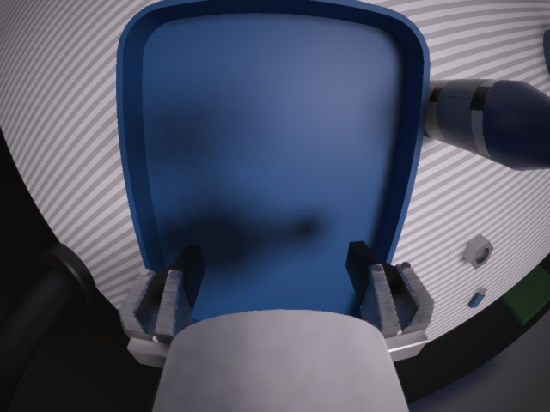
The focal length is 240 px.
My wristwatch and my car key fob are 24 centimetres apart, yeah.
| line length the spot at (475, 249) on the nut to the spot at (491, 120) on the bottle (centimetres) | 18 |
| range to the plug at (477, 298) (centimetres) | 22 |
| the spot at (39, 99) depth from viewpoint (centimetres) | 13 |
